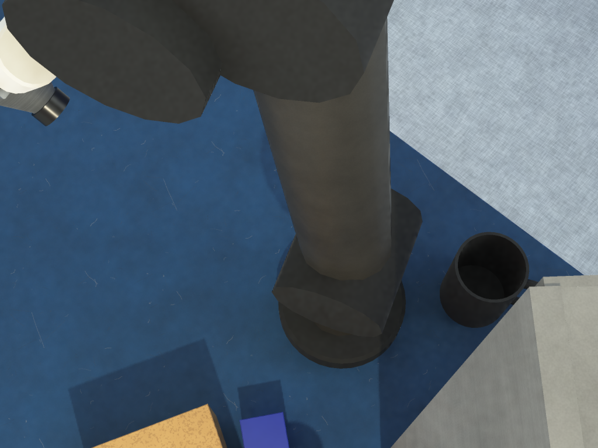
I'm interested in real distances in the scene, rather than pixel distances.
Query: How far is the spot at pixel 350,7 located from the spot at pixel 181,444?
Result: 0.568 m
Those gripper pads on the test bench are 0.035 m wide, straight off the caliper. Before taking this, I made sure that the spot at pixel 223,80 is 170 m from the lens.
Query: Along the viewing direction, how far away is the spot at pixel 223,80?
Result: That 170 m doesn't fit this picture. I'd estimate 1.046 m.
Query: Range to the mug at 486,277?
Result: 0.954 m
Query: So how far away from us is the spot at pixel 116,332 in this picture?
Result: 0.94 m
